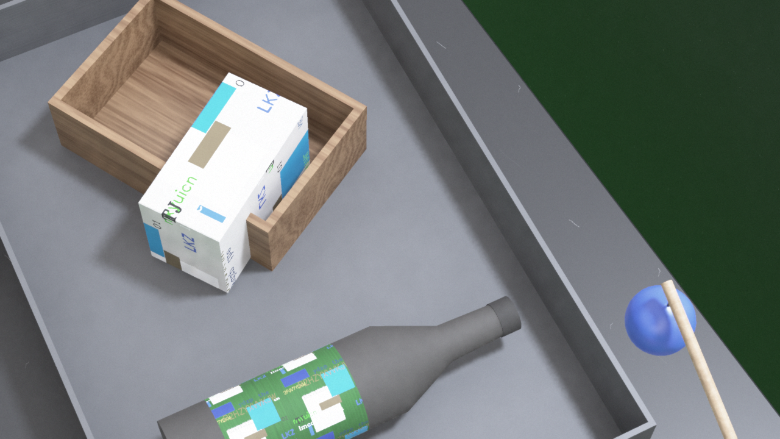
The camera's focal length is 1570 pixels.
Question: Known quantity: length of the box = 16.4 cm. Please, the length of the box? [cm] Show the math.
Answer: Real span ≈ 16.4 cm (your figure)
No estimate is needed, so the answer is 16.4 cm.
